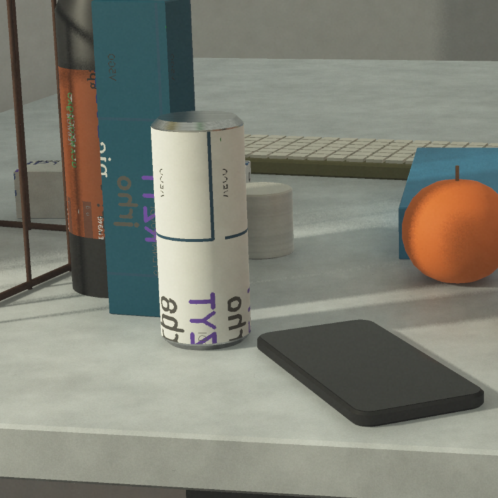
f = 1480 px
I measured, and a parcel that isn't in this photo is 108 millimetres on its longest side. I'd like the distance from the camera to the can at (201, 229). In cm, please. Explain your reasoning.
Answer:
True size ≈ 13.8 cm
Edge pixels: (196, 110), (205, 349)
Apparent size = √((205 - 196)² + (349 - 110)²) = 239 px
Depth = focal length · true size / apparent size = 1480 · 13.8 / 239 = 85.5 cm
